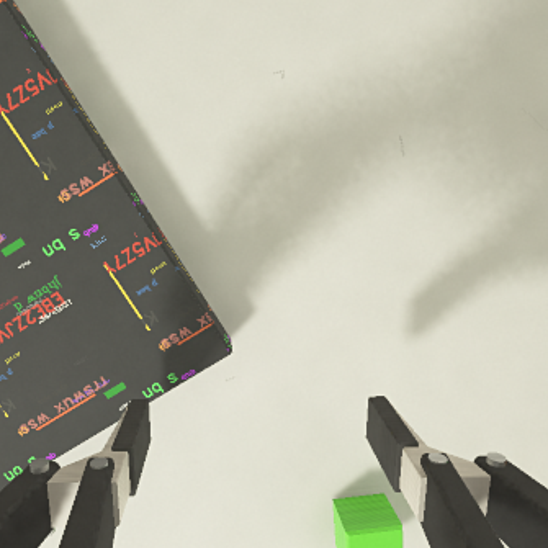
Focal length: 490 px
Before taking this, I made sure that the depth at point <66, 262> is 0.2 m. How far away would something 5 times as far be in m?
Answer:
1 m.
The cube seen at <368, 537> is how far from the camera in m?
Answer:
0.23 m.
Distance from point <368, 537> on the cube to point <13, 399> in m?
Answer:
0.18 m.
